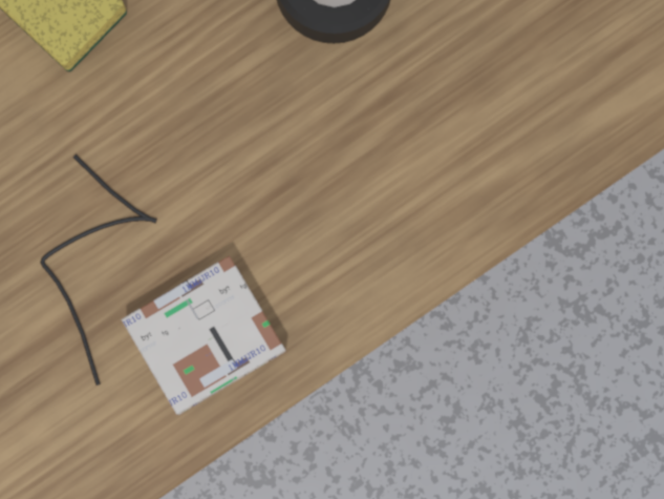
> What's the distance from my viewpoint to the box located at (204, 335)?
~920 mm
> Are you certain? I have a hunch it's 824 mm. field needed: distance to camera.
~920 mm
